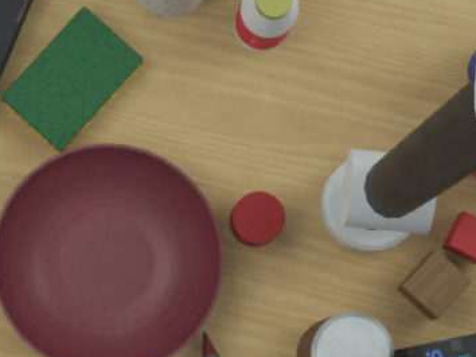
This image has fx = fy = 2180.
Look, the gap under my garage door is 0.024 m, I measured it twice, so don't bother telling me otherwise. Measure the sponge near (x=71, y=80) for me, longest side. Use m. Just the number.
0.11
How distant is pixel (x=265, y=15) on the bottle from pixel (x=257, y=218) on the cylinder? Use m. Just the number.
0.18
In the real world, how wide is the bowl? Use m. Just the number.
0.19
